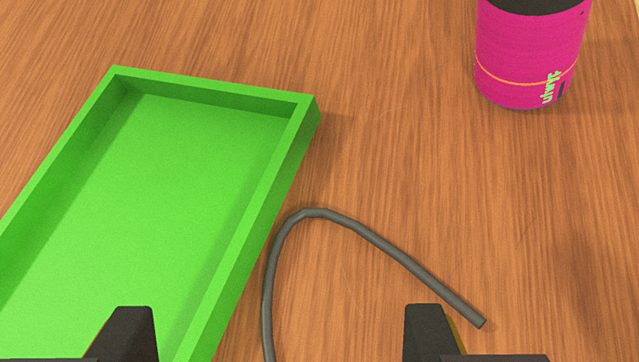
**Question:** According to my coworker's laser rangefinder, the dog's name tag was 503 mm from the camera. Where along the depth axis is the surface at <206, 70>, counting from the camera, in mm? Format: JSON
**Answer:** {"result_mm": 368}

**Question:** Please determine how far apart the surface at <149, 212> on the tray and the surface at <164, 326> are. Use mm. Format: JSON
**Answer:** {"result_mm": 73}

